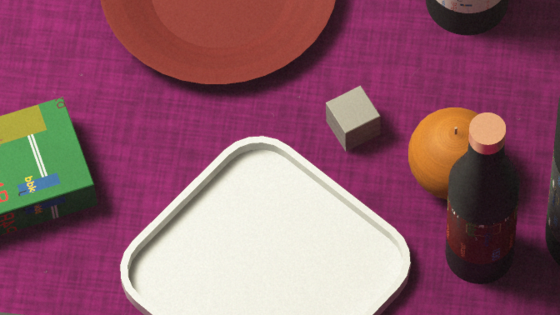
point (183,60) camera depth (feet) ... 9.7
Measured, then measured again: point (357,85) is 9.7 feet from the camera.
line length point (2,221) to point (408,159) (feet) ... 1.2
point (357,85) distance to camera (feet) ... 9.7
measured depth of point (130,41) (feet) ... 9.7
